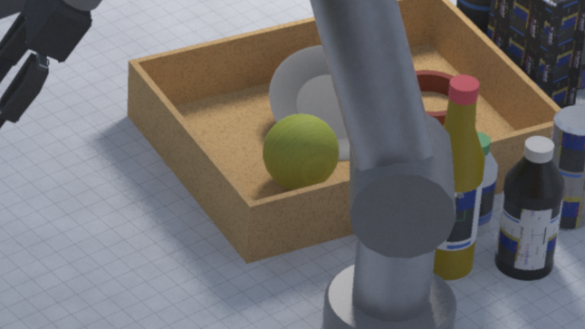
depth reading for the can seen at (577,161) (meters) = 2.8
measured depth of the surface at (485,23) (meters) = 3.08
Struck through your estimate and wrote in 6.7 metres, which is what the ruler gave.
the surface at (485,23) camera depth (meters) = 6.7
